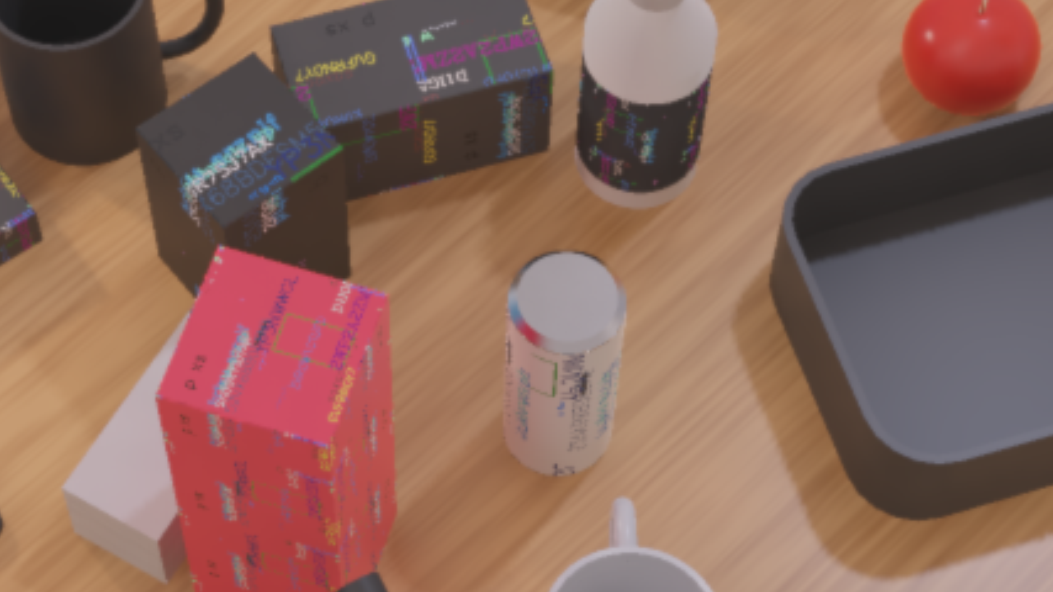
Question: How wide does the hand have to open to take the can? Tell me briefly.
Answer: I'd put it at 50 millimeters.

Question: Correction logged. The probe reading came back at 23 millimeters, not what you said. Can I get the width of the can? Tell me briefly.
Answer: 23 millimeters

